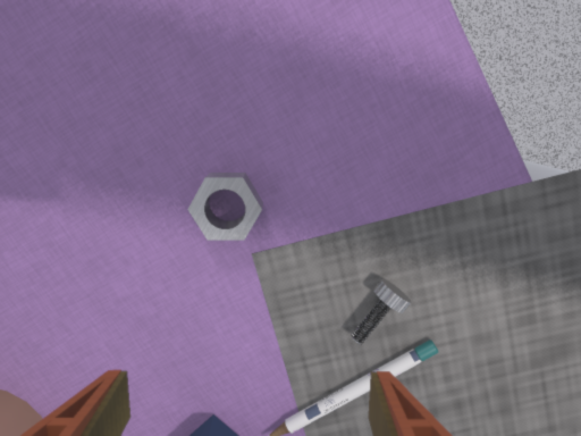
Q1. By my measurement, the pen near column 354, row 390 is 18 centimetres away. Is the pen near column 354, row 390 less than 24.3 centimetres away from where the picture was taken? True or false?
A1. True

